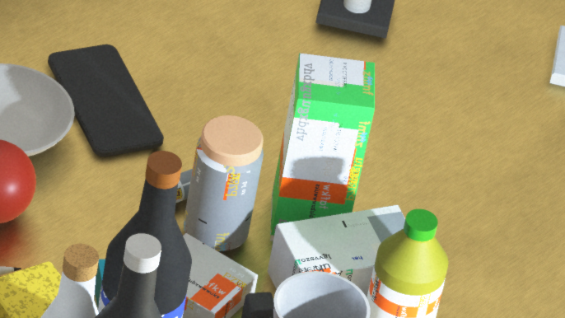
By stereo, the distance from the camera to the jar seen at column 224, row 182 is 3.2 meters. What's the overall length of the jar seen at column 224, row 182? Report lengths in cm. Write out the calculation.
Distance from the camera ≈ 320.0 cm (as stated)
Edge pixels: (212, 247), (236, 116)
Size in pixels = √((236 - 212)² + (247 - 116)²) = 133 px
Focal length ≈ 3330 px
Physical size = distance from the camera · size in pixels / focal length = 320.0 · 133 / 3330 = 12.8 cm
